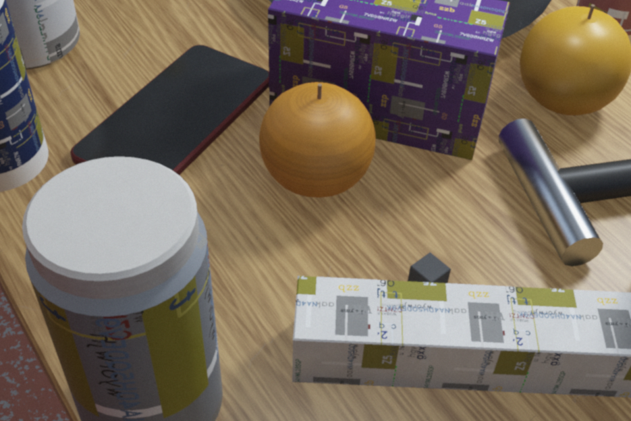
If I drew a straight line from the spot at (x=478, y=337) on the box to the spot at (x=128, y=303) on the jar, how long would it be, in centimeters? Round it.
about 19 cm
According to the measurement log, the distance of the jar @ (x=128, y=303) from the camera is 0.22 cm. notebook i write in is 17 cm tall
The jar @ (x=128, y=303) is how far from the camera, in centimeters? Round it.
0.22 cm can't be right. It looks like about 32 cm.
